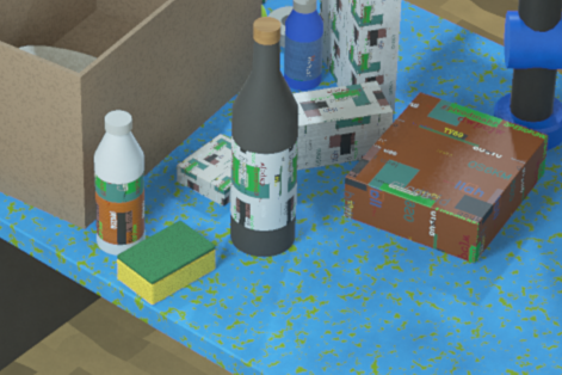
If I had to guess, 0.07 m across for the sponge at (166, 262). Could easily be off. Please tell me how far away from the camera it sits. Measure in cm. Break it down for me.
Physical size ≈ 7.1 cm
Edge pixels: (151, 235), (180, 287)
Size in pixels = sqrt((180 - 151)^2 + (287 - 235)^2) = 60 px
Focal length ≈ 2480 px
Depth = focal length * physical size / size in pixels = 2480 * 7.1 / 60 = 293.5 cm
